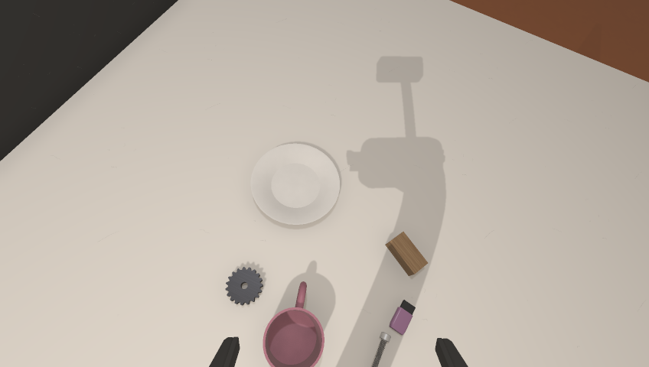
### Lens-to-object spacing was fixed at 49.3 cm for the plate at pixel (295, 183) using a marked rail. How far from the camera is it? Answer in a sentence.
The depth is 49.3 cm.

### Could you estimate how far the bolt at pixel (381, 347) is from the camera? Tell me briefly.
40.5 cm.

